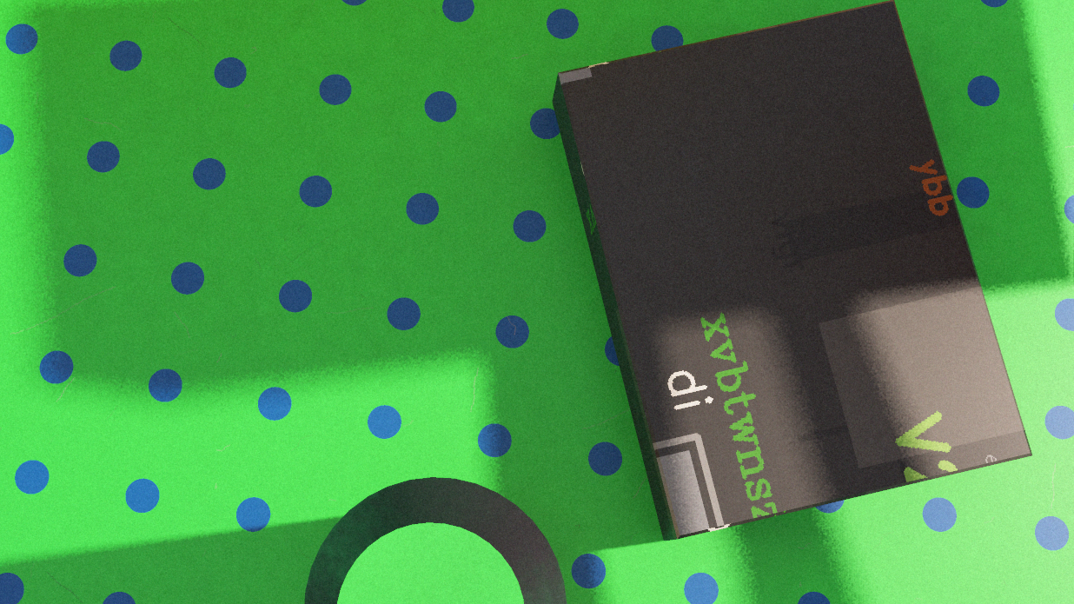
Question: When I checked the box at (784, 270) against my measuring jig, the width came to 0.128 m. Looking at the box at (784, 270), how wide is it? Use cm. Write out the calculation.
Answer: Actual size = 12.8 cm (given)
No estimate is needed, so the answer is 12.8 cm.
